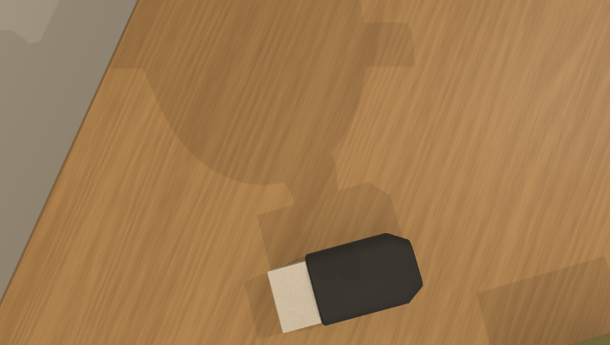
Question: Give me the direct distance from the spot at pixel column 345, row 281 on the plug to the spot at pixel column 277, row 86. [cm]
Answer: 7.4

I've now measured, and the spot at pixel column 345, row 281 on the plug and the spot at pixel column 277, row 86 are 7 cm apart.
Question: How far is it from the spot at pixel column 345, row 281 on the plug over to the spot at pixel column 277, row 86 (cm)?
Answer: 7

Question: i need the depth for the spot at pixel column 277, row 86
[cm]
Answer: 16.9

